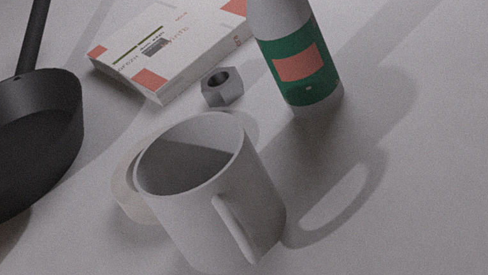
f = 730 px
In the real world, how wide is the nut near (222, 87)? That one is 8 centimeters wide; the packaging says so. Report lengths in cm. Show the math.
Physical size = 8.0 cm (as stated)
So the width is 8.0 cm.
